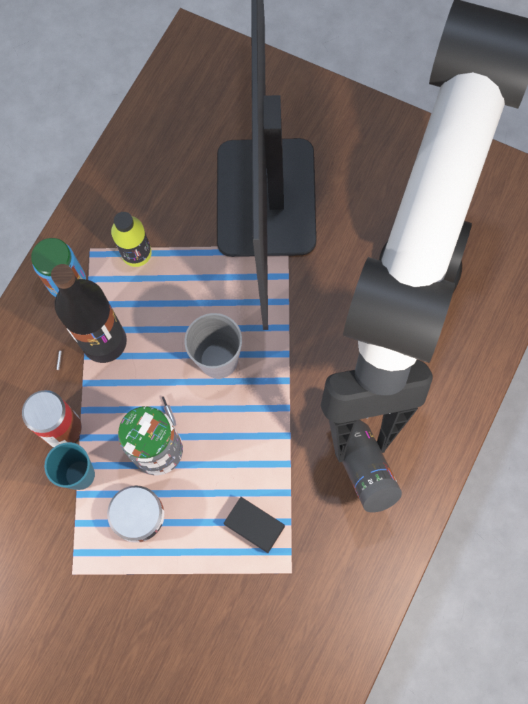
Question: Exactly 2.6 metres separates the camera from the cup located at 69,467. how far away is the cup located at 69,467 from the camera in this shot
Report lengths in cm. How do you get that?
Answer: Distance ≈ 260.0 cm, as given
No estimate is needed, so the answer is 260.0 cm.
